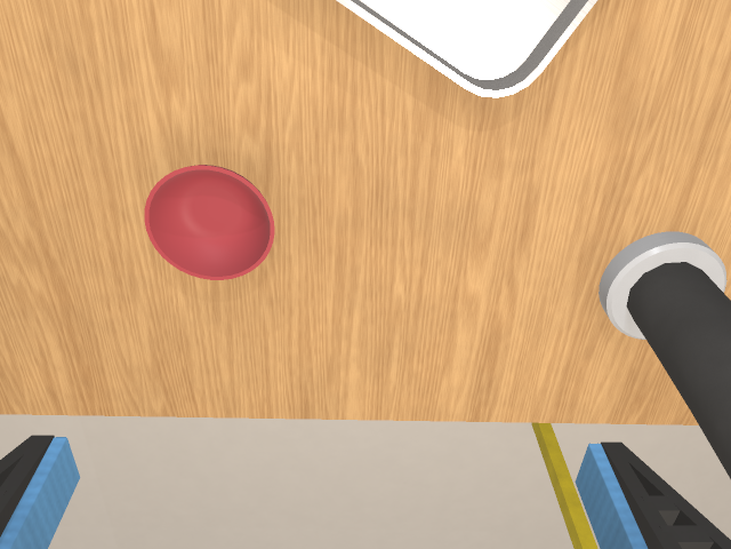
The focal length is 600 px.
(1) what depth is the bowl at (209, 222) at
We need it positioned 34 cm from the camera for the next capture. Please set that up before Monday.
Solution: 43.5 cm.
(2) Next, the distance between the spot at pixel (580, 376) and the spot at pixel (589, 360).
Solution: 1.9 cm.
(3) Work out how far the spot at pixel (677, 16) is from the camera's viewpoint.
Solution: 37 cm.
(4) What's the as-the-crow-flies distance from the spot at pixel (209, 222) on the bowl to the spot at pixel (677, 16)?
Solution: 33.5 cm.
